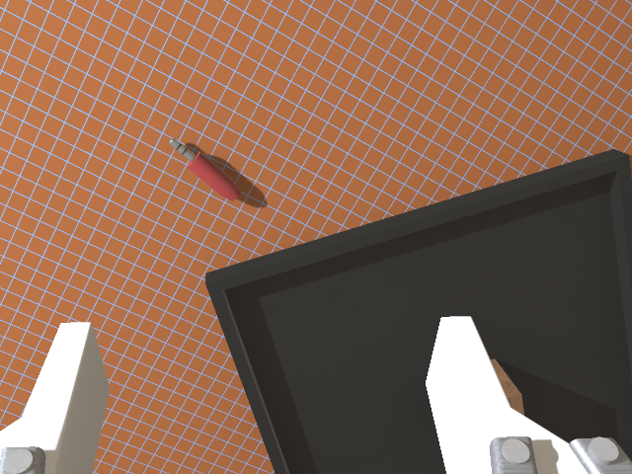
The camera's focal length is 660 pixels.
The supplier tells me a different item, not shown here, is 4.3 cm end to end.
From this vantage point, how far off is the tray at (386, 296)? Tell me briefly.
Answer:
It's roughly 35.8 cm from the lens.
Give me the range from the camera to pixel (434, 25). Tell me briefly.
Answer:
Approximately 31.6 cm.
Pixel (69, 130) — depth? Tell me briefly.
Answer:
Looks like 31 cm.
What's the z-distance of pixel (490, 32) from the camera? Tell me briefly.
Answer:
It's roughly 32.1 cm from the lens.
